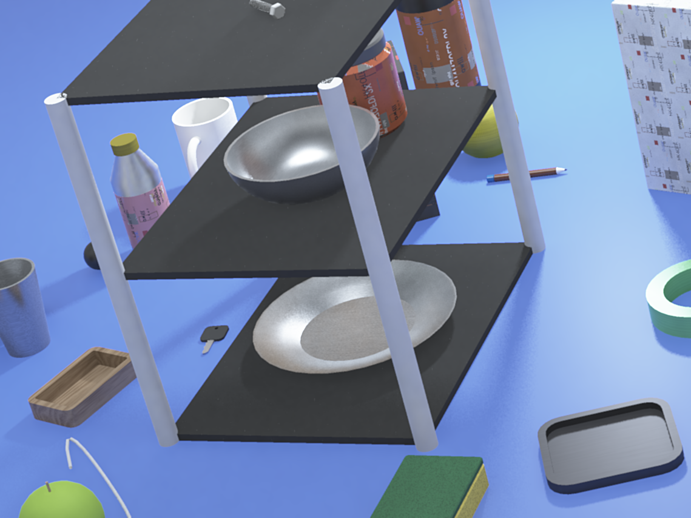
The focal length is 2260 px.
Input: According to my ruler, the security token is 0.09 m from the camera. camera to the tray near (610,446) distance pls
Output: roughly 1.99 m
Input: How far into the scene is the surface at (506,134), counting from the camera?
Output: roughly 2.26 m
